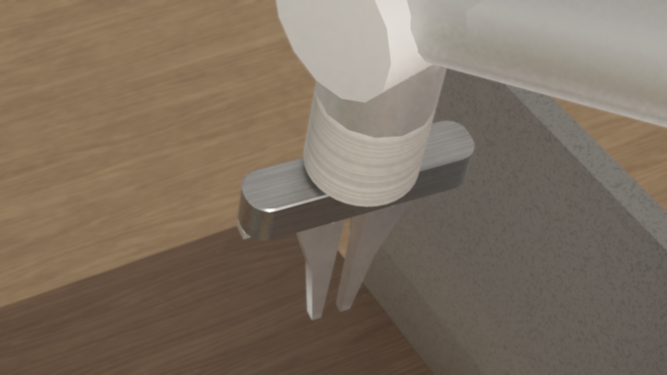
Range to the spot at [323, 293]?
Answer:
About 933 millimeters from the camera.
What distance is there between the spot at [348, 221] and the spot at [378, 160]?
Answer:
Straight line: 1866 millimeters.
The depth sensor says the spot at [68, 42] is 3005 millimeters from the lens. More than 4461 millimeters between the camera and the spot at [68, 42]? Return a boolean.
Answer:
False
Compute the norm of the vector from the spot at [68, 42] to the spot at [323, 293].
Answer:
2144 millimeters
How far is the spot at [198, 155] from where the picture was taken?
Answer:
The camera is 2784 millimeters from the spot at [198, 155].
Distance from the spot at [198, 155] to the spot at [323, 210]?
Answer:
1946 millimeters
